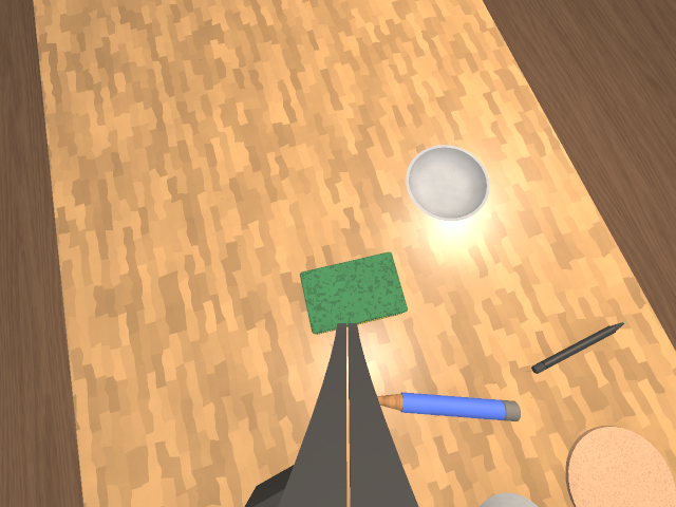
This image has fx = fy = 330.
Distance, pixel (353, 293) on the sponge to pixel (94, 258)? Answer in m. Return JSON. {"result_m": 0.262}
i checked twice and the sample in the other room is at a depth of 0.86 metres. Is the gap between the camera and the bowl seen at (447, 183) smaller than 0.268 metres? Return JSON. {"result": false}
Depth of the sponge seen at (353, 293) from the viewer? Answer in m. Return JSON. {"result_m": 0.293}
